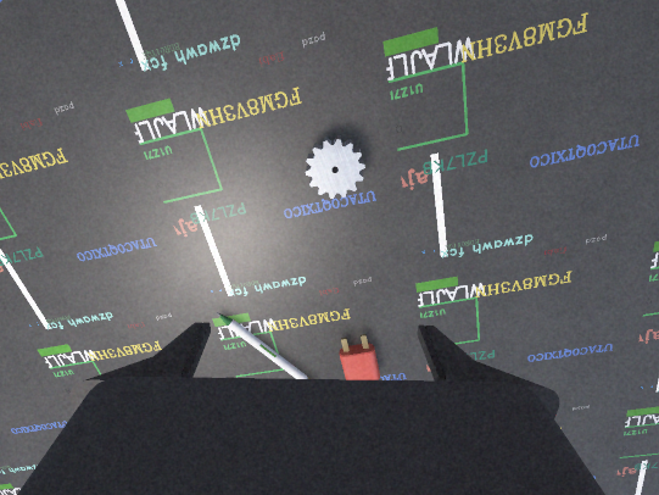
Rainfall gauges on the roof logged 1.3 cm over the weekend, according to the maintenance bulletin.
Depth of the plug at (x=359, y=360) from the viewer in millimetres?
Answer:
Approximately 436 mm.
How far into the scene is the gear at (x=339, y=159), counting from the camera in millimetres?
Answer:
Depth: 341 mm.
